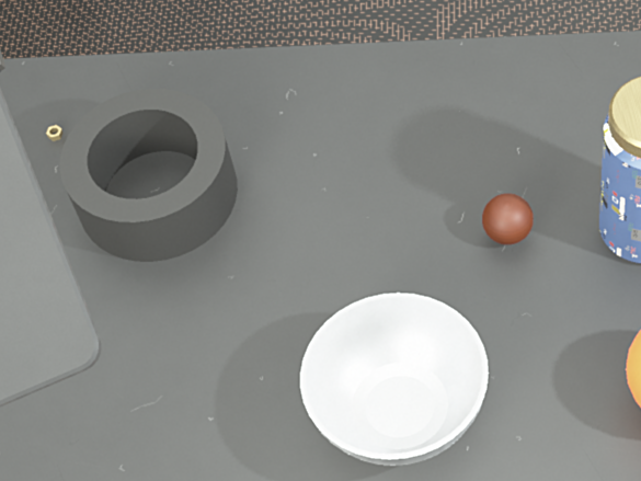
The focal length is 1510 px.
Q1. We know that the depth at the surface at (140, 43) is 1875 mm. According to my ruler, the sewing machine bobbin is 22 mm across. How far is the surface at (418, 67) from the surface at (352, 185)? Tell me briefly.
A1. A string stretched from the surface at (418, 67) to the surface at (352, 185) would measure 90 mm.

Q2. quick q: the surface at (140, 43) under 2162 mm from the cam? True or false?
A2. True.

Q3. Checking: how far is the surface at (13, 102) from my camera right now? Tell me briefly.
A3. Seen from the camera, the surface at (13, 102) lies at a depth of 894 mm.

